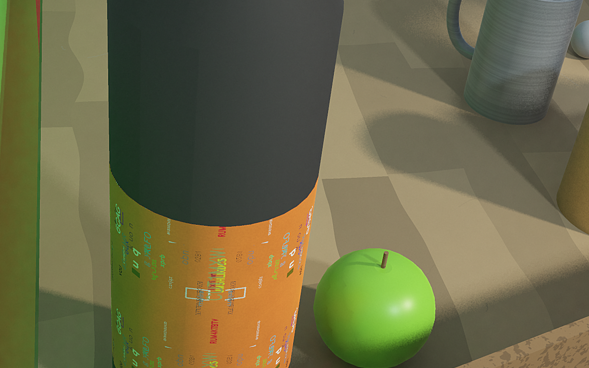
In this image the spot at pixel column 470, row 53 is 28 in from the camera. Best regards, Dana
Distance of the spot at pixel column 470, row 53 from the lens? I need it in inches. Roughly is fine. 28 in
